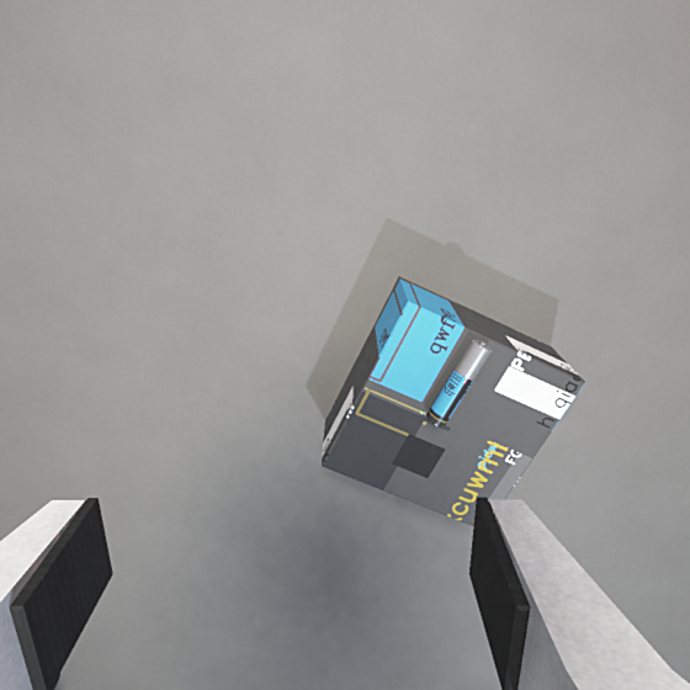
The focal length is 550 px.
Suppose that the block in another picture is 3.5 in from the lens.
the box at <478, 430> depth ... 11 in
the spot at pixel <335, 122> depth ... 11 in
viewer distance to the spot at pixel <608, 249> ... 11 in
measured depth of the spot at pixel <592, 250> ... 11 in
